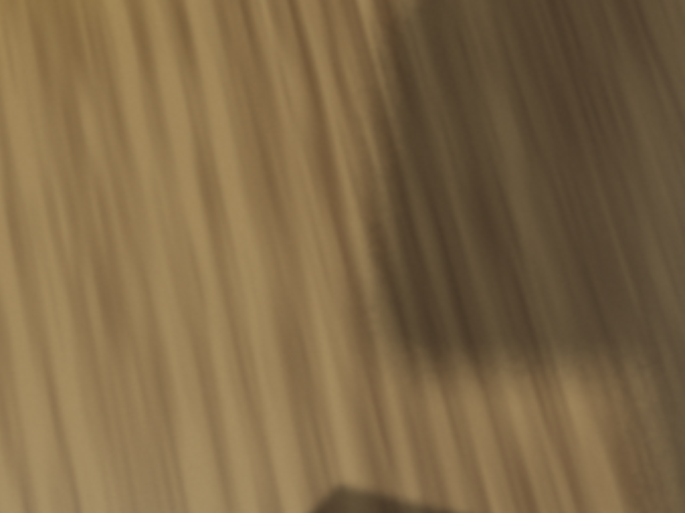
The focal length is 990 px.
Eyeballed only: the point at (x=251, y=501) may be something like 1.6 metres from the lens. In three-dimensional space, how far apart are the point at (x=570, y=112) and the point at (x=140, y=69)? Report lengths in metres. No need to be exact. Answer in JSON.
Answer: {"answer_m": 0.05}
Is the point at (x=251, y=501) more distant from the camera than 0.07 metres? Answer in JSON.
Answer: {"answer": true}
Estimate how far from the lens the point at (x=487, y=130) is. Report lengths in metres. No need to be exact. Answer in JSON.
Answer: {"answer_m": 0.12}
